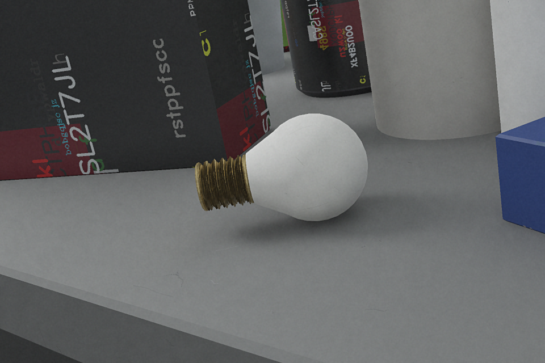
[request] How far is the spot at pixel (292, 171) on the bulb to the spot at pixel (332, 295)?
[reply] Approximately 1.8 inches
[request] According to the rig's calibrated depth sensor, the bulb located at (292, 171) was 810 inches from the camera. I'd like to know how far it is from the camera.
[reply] 810 inches can't be right. It looks like about 8.4 inches.
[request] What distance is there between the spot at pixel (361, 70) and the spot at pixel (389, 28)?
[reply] Approximately 4 inches
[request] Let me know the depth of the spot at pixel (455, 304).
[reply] Approximately 6.6 inches
